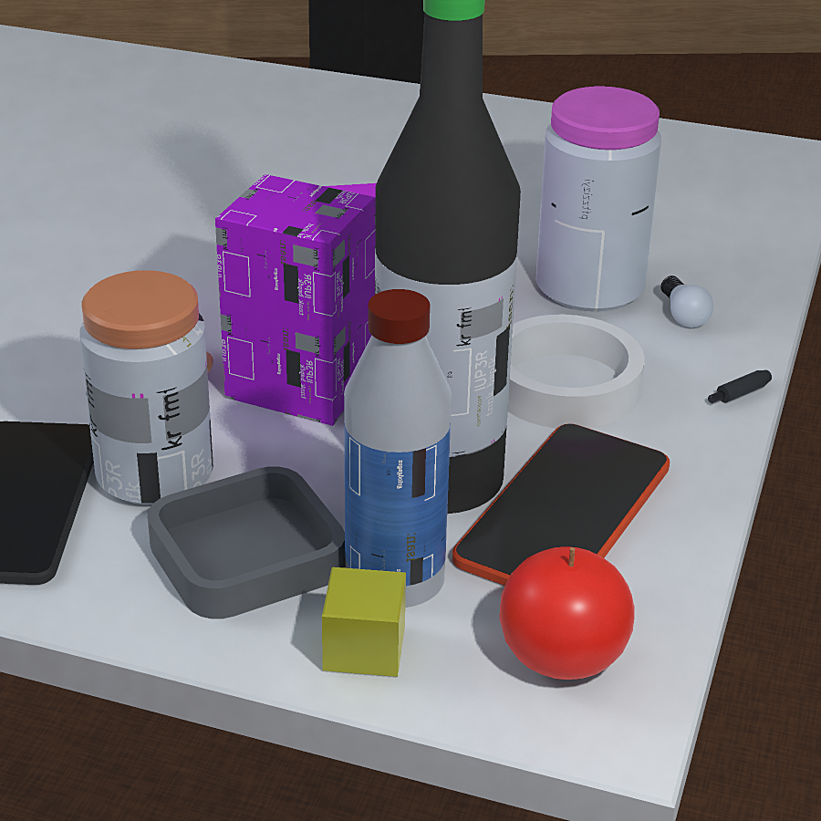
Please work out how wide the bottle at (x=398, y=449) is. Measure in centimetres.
Maybe 5.3 centimeters.
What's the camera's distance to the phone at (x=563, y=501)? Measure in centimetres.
It's 95.1 centimeters away.
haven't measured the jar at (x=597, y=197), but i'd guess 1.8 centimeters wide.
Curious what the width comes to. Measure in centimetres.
Somewhere near 7.2 centimeters.
